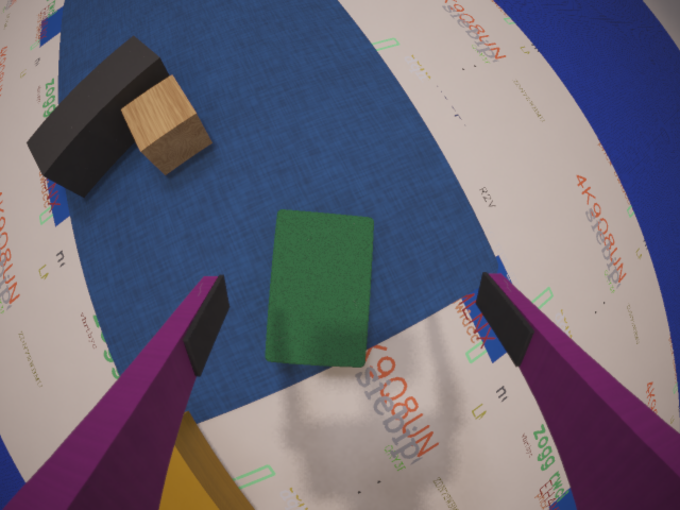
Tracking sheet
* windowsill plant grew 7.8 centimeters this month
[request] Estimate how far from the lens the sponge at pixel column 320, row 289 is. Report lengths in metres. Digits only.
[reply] 0.215
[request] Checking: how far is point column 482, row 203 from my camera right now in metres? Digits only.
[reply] 0.269
